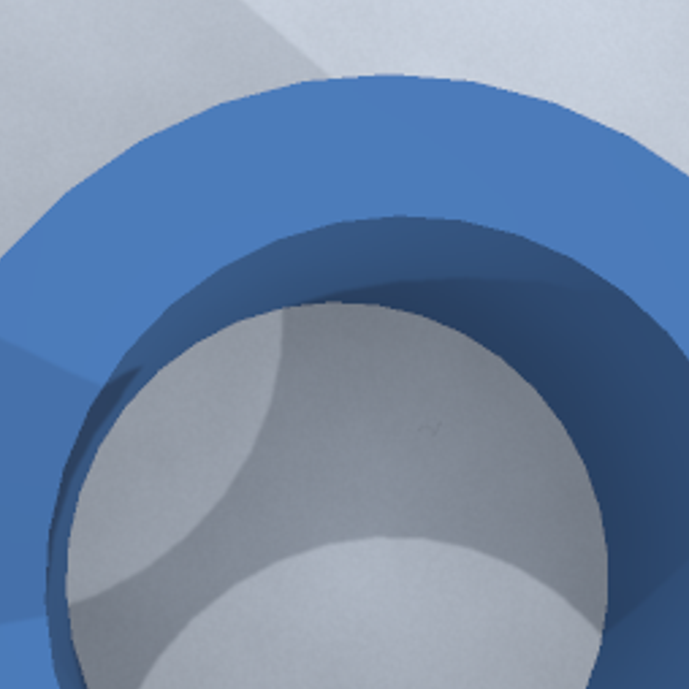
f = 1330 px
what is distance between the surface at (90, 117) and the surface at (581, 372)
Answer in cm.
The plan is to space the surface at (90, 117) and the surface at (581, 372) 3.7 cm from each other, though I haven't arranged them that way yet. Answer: about 7.7 cm
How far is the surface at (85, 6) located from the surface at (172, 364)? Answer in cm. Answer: about 5.2 cm
